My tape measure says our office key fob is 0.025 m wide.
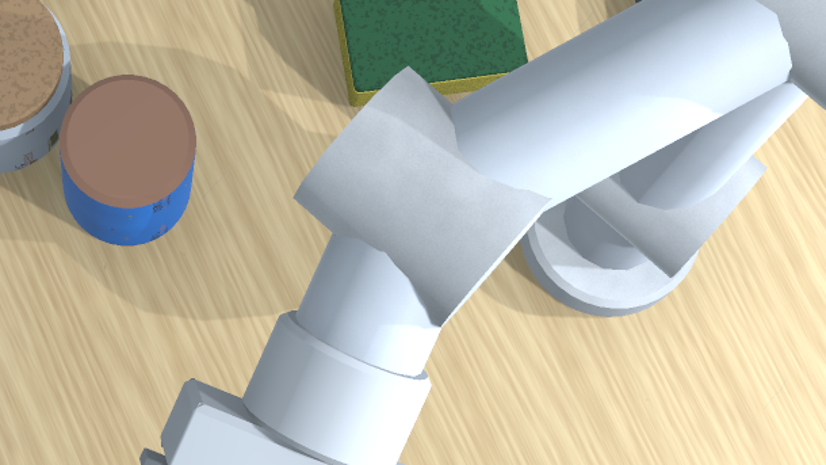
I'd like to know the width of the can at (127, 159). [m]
around 0.07 m
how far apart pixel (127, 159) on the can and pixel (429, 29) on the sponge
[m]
around 0.21 m
